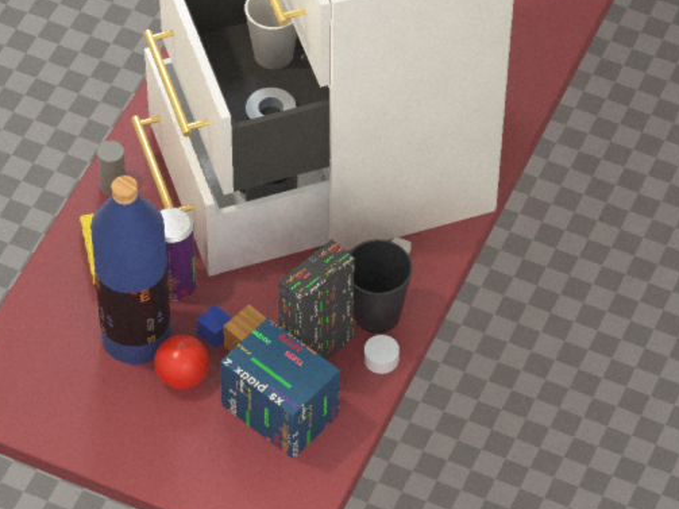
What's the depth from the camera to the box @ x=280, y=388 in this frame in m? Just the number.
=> 3.69
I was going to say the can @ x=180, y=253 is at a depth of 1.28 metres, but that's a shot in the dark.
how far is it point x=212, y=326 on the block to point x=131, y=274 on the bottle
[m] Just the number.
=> 0.19
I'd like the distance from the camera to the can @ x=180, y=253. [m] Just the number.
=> 3.8
